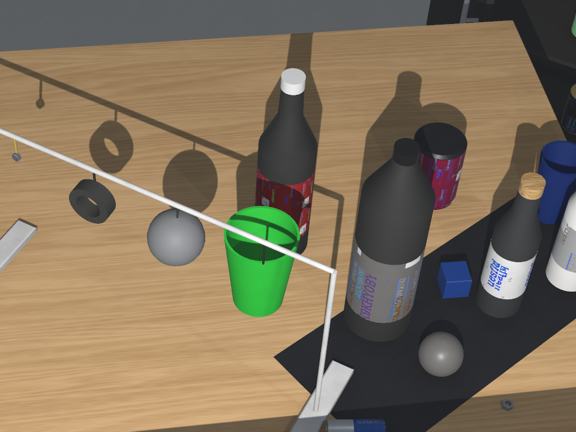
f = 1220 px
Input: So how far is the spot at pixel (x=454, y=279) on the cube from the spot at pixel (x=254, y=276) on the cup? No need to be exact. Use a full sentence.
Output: Measured in 3D, the distance from the spot at pixel (x=454, y=279) on the cube to the spot at pixel (x=254, y=276) on the cup is 0.4m.
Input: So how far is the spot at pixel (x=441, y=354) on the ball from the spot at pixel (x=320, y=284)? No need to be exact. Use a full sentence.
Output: Measured point to point, the spot at pixel (x=441, y=354) on the ball and the spot at pixel (x=320, y=284) are 0.2m apart.
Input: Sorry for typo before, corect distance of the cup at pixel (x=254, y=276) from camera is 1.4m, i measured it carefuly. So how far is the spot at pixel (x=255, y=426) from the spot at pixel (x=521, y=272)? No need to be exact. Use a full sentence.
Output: The spot at pixel (x=255, y=426) and the spot at pixel (x=521, y=272) are 0.4m apart.
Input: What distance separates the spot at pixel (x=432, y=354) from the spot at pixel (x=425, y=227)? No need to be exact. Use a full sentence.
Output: Measured in 3D, the distance from the spot at pixel (x=432, y=354) to the spot at pixel (x=425, y=227) is 0.2m.
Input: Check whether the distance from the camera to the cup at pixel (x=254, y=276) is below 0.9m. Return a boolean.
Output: false
